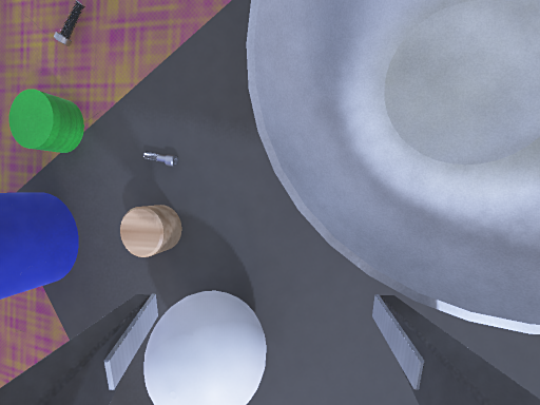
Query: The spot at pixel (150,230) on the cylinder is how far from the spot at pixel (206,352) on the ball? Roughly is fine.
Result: Approx. 8 centimeters.
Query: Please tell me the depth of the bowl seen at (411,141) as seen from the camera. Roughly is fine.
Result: Approx. 13 centimeters.
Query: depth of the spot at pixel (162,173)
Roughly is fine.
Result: Approx. 17 centimeters.
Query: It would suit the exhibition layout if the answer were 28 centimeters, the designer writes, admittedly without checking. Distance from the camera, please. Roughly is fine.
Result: Approx. 17 centimeters.
